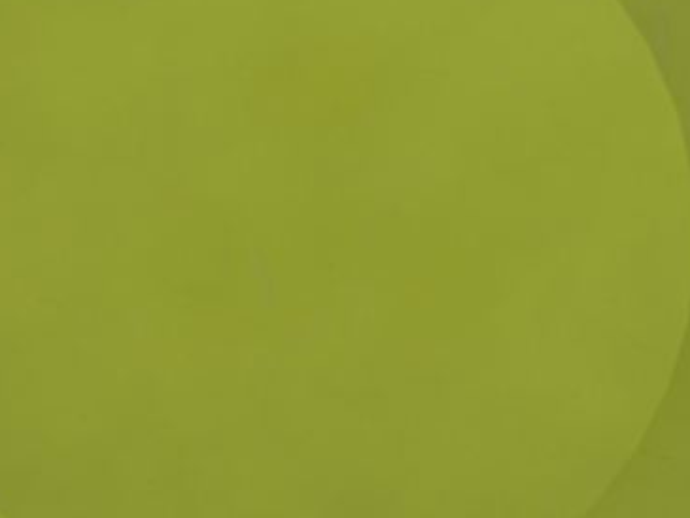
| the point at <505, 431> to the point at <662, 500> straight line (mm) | 30 |
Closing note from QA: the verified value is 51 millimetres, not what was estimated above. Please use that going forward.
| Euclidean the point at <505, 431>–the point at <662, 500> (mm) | 51 |
